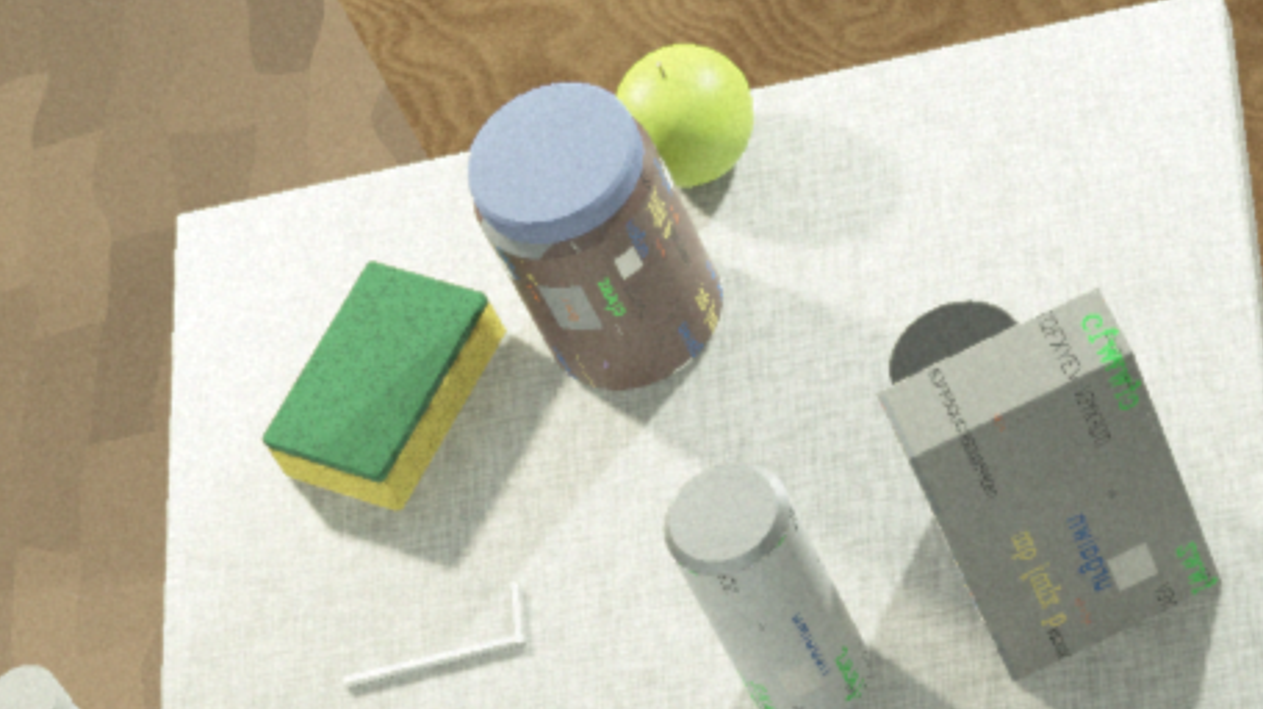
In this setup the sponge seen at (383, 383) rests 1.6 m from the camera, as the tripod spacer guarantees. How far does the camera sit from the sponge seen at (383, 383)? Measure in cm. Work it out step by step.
Depth ≈ 160.0 cm (from the question)
No estimate is needed, so the answer is 160.0 cm.
